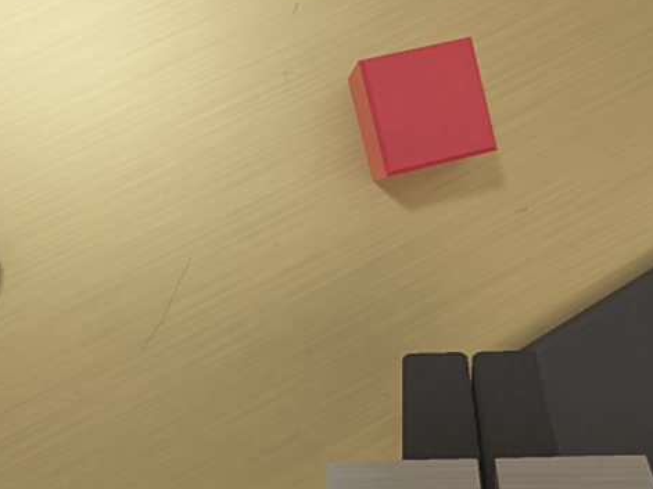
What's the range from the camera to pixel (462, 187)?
189 mm.

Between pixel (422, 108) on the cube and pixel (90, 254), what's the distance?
87 mm.

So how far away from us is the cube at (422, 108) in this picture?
161 mm.

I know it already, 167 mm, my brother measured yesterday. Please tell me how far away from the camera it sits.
167 mm.

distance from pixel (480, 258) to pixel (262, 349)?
63 mm.

